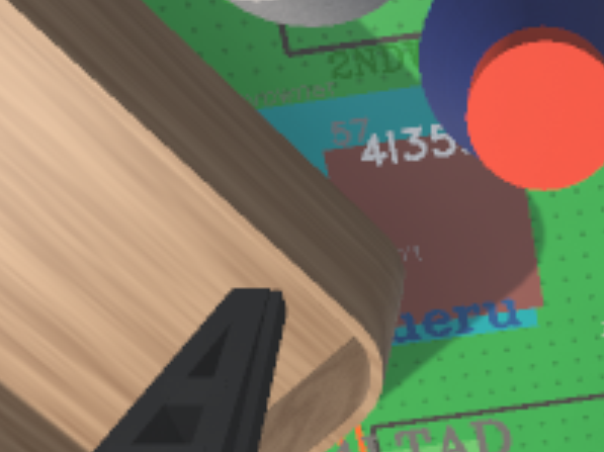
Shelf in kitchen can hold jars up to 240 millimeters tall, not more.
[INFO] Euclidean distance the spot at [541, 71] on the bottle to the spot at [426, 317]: 197 millimeters.
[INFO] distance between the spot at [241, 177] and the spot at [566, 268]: 123 millimeters.
